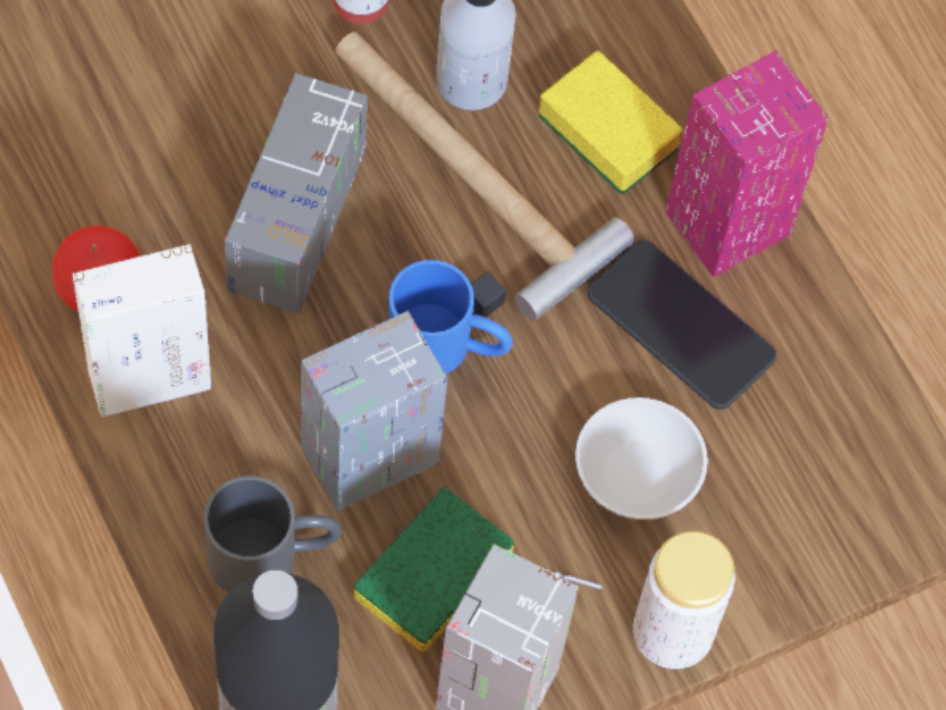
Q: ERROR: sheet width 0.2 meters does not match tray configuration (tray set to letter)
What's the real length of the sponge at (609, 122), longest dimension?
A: 0.11 meters
